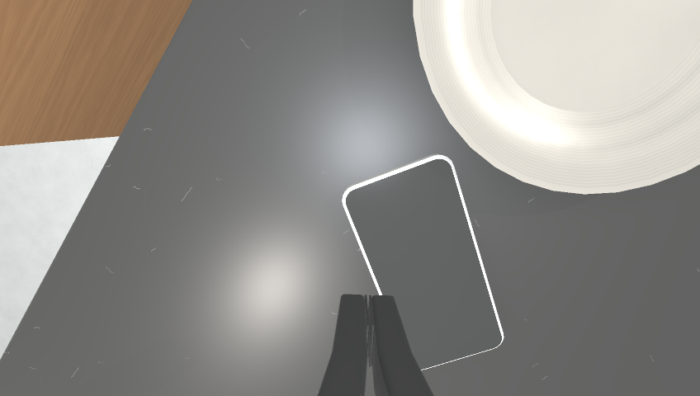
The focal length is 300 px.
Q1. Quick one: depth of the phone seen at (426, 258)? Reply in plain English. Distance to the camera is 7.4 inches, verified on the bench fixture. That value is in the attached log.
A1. No need to estimate: it's 7.4 inches.

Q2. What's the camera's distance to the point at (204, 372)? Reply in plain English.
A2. 8.8 inches.

